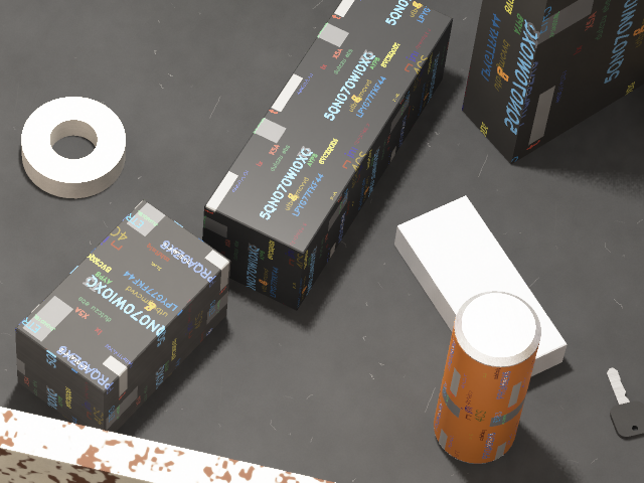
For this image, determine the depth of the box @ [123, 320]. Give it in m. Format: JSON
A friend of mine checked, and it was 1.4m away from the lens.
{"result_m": 1.4}
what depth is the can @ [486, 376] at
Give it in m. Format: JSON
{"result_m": 1.36}
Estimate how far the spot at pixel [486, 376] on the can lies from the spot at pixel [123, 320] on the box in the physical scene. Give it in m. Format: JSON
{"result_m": 0.18}
